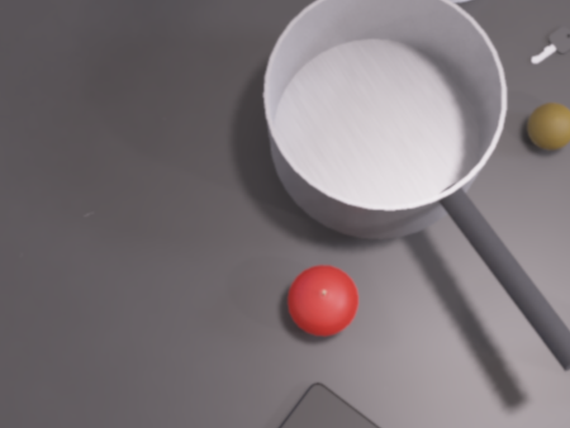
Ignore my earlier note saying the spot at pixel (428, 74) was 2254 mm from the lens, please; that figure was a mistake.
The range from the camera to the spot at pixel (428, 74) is 1130 mm.
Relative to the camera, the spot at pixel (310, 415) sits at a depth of 1044 mm.
